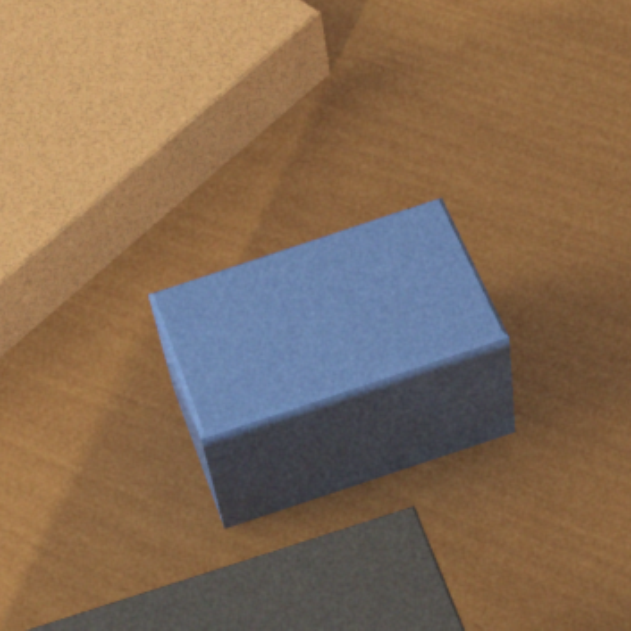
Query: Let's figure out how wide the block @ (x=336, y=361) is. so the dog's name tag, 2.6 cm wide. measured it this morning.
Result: 8.3 cm
